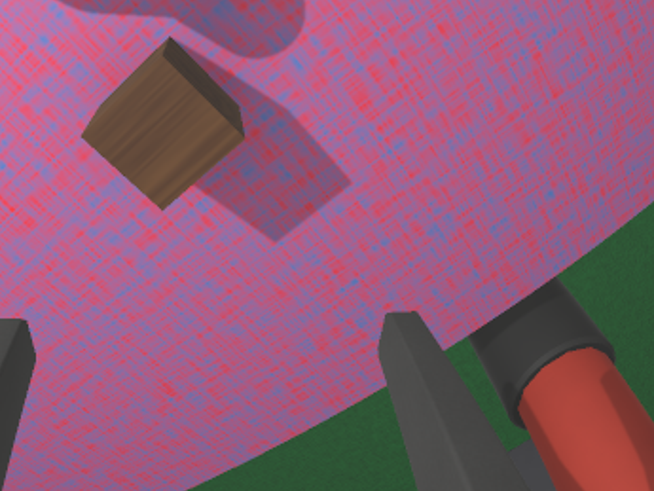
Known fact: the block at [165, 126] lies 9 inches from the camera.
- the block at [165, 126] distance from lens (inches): 9
